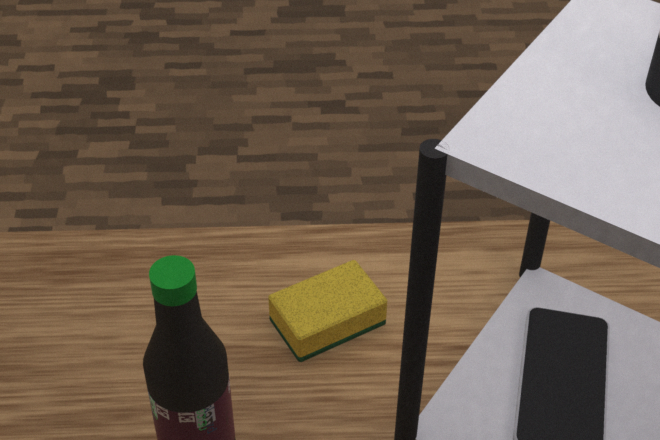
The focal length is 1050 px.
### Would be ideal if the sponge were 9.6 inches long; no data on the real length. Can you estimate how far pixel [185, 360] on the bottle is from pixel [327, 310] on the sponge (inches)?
The Euclidean distance from pixel [327, 310] on the sponge to pixel [185, 360] on the bottle measures 8.8 inches.

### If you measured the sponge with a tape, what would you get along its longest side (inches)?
The true length of the sponge, not its pixel size, is 3.8 inches.

